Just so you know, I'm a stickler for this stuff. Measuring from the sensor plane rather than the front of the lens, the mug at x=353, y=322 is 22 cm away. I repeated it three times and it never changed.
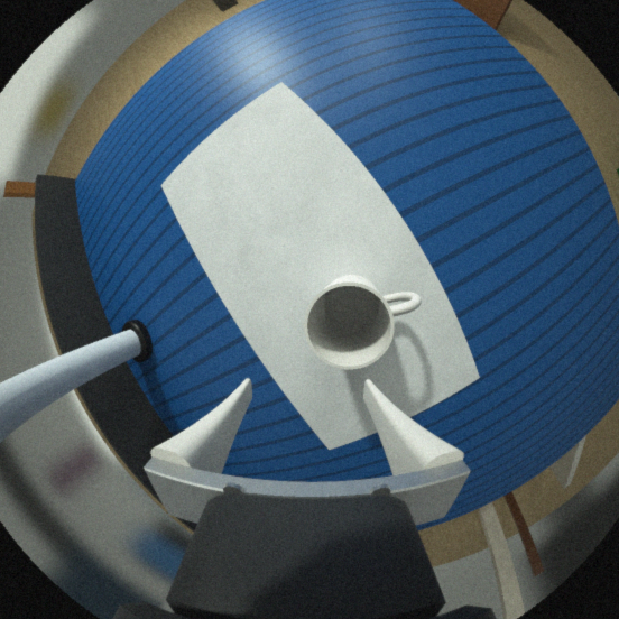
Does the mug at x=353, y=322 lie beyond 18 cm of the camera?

yes

